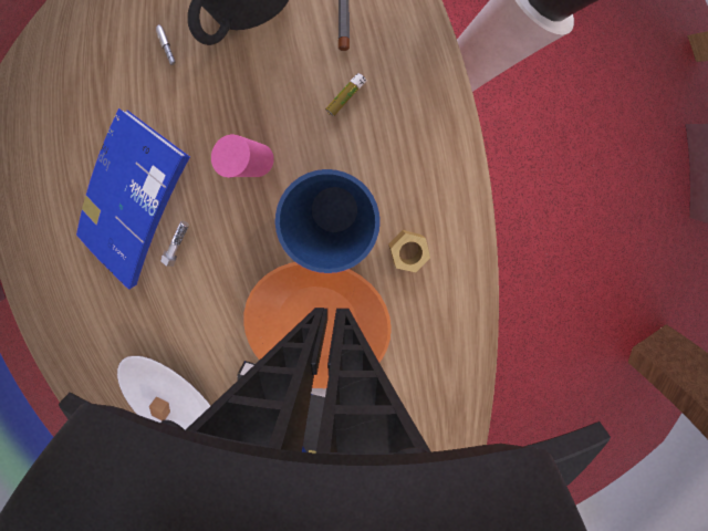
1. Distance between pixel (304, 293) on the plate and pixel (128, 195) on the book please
8.6in
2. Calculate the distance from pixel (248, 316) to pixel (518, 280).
38.6in
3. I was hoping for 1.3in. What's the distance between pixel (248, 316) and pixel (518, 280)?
38.6in
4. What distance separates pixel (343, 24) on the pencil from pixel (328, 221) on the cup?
7.3in
